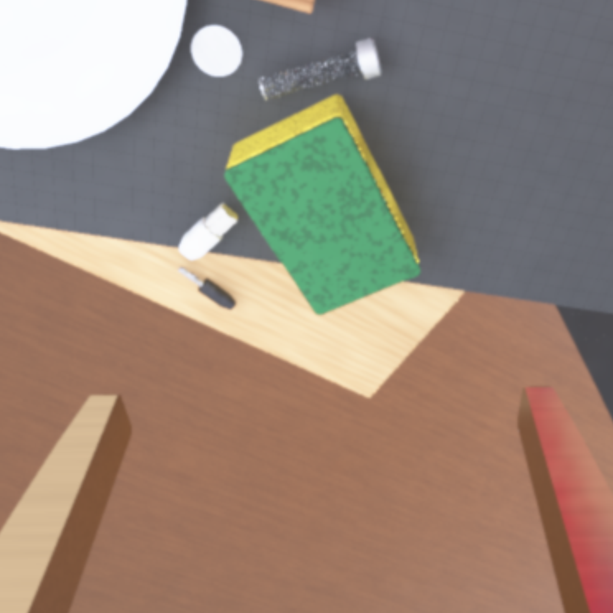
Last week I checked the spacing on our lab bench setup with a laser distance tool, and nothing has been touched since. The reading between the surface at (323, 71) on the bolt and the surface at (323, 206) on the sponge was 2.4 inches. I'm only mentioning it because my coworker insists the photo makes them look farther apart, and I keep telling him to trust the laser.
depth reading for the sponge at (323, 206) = 11.7 inches
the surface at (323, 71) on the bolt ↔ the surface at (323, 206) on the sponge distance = 2.4 inches
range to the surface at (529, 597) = 81.2 inches
